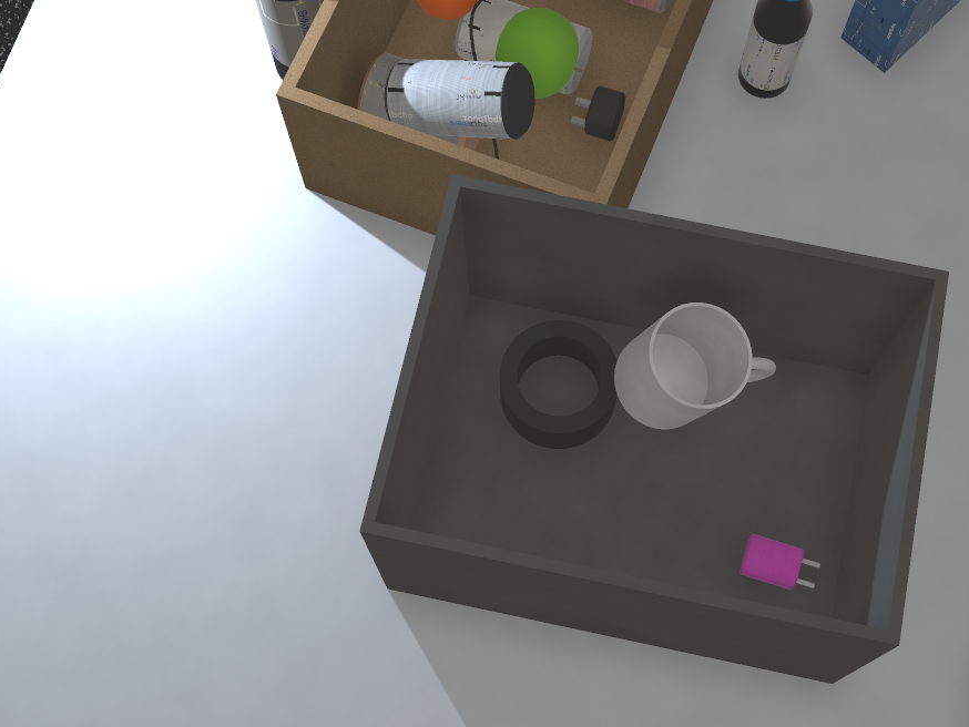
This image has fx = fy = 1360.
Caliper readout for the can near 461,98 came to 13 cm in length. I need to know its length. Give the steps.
True size: about 13.0 cm (your figure)
No estimate is needed, so the answer is 13.0 cm.
